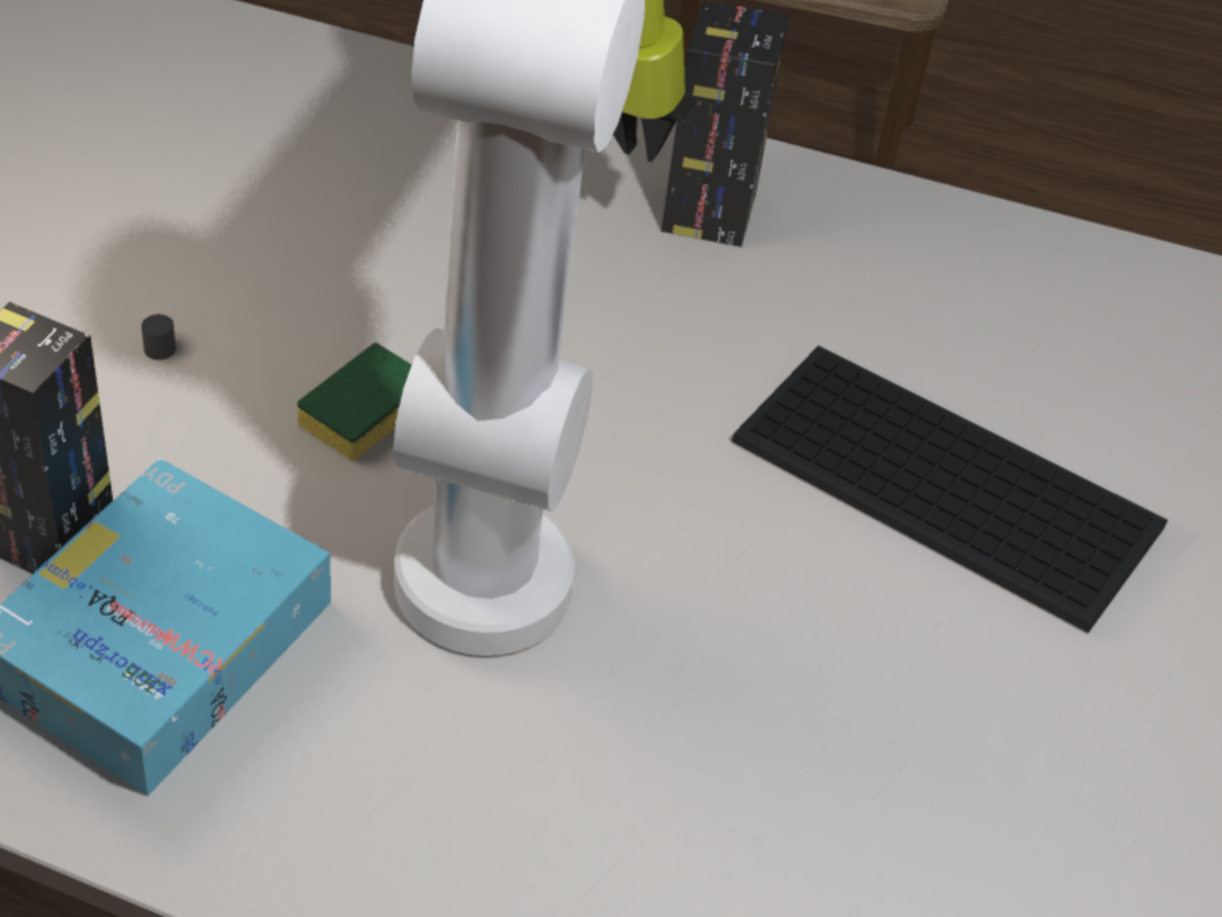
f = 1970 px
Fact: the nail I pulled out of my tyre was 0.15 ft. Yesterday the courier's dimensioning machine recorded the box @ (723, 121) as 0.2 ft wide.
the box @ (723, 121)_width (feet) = 0.2
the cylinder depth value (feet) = 4.7
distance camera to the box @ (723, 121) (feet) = 4.8
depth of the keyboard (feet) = 4.4
